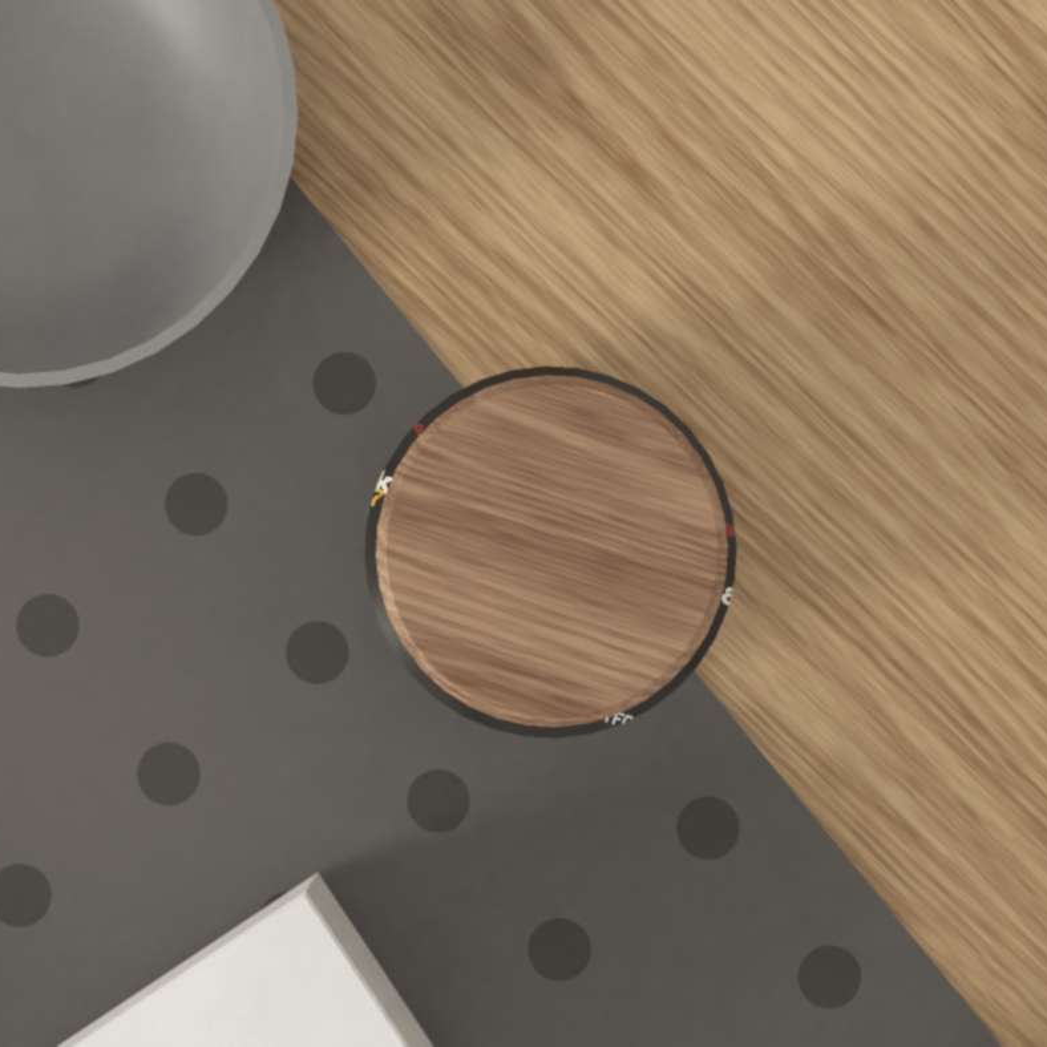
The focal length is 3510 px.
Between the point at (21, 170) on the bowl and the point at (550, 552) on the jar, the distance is 194 millimetres.
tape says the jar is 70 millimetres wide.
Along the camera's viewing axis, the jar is 664 millimetres out.
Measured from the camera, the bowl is 791 millimetres away.
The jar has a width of 70 millimetres.
